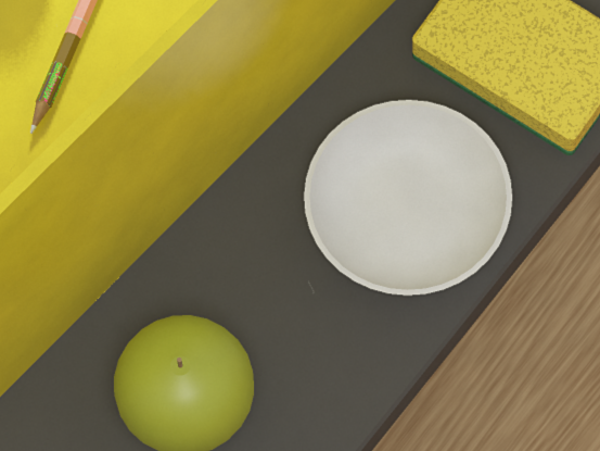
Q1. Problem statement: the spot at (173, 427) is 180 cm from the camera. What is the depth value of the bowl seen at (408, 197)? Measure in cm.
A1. Relative to the camera, the bowl seen at (408, 197) sits at a depth of 190 cm.

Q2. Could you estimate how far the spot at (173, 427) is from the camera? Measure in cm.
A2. The spot at (173, 427) has a depth from the camera of 180 cm.

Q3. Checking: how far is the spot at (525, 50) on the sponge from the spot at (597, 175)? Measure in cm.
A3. From the spot at (525, 50) on the sponge to the spot at (597, 175) it is 82 cm.

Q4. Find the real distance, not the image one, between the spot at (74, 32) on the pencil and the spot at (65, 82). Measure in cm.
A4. The distance from the spot at (74, 32) on the pencil to the spot at (65, 82) is 3 cm.

